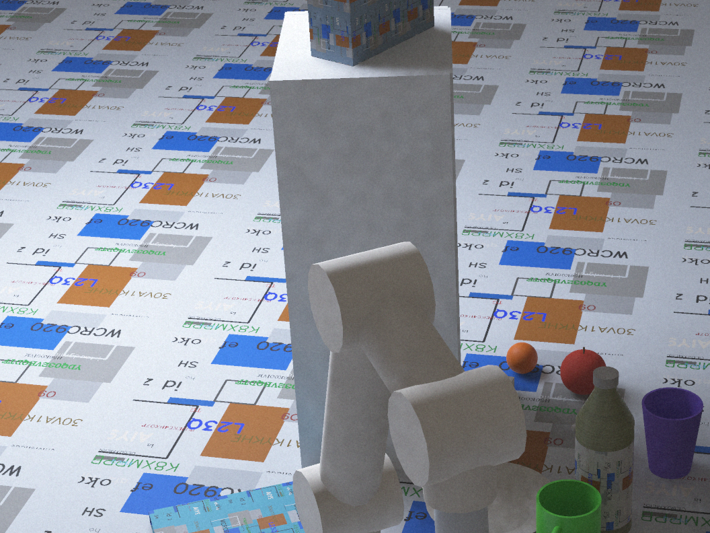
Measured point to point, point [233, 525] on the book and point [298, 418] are 0.17 metres apart.
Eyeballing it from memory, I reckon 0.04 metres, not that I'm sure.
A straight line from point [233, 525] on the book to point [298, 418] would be 0.17 metres long.
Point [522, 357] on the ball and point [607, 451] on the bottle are 0.4 metres apart.
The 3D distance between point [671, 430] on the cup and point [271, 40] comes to 1.81 metres.
